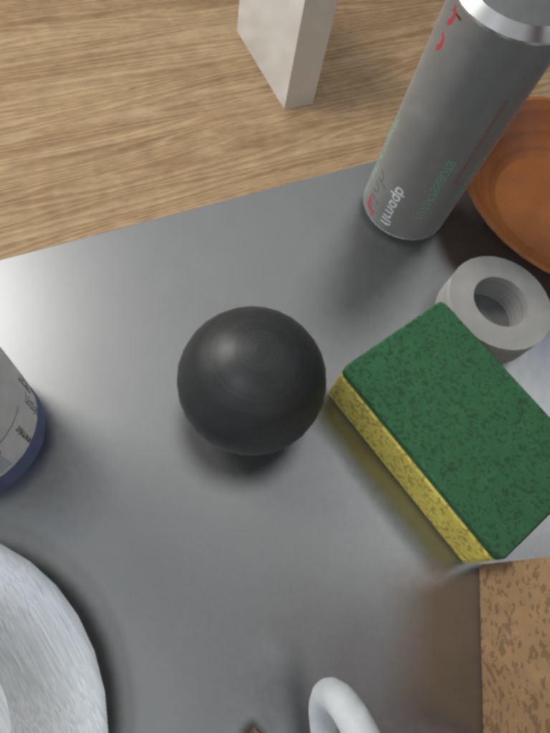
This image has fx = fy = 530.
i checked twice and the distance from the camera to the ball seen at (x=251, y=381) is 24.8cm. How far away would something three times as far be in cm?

74.4 cm

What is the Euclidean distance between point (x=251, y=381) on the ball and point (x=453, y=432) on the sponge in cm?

roughly 12.3 cm

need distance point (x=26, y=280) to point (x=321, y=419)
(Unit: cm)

roughly 20.8 cm

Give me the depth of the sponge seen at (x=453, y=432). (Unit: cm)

roughly 29.3 cm

